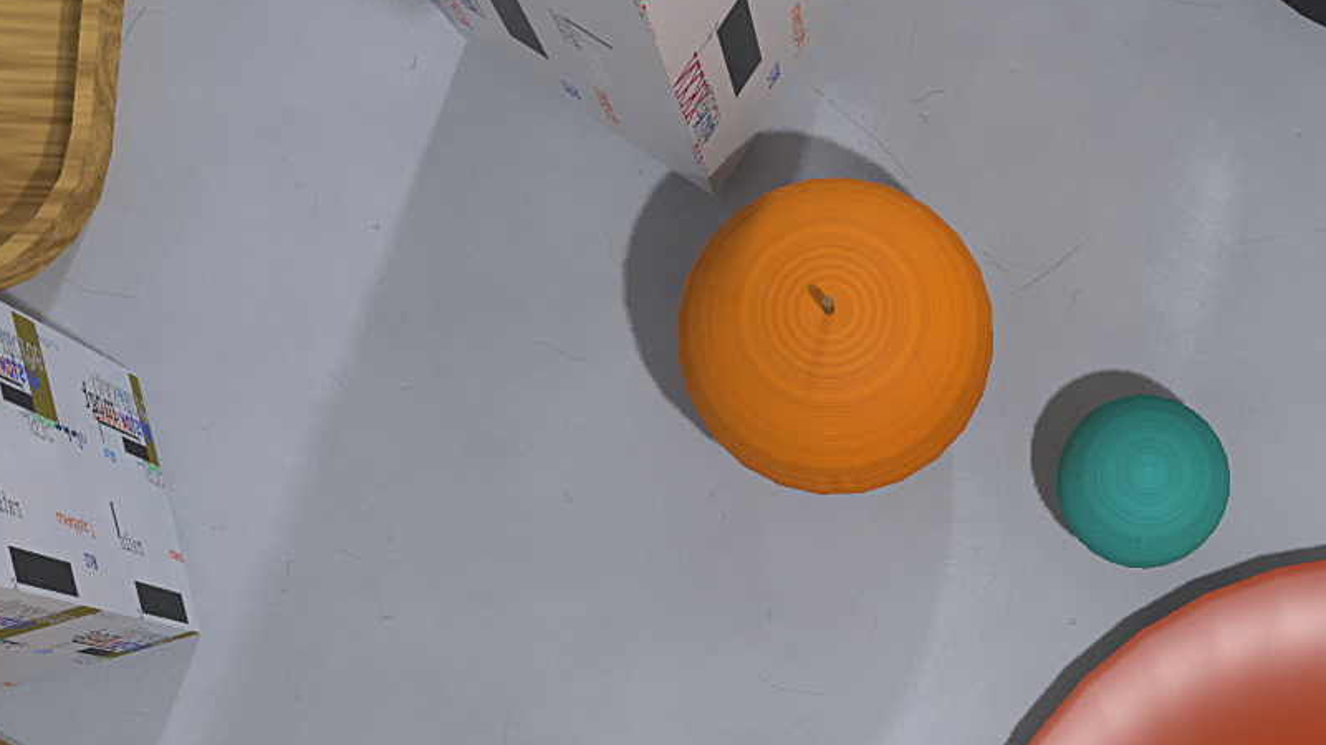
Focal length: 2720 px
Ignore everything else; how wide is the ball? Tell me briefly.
Measured across, the ball comes to 4.2 centimeters.
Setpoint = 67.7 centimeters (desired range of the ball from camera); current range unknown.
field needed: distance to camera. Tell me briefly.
Relative to the camera, the ball sits at a depth of 64.9 centimeters.
